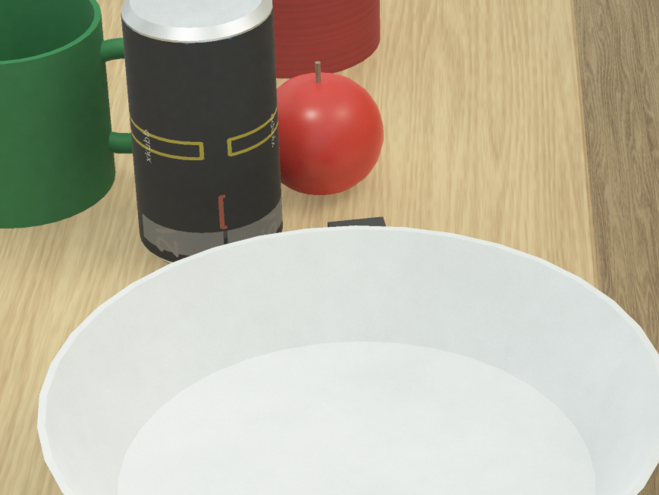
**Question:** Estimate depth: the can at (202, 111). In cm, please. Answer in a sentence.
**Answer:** Measured from the camera, the can at (202, 111) is 97.2 centimeters away.

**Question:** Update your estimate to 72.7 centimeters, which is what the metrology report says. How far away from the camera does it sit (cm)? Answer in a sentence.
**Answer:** The can at (202, 111) has a depth from the camera of 72.7 centimeters.

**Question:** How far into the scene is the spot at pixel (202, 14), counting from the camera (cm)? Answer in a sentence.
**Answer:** The z-distance from the camera to the spot at pixel (202, 14) is 72.2 centimeters.

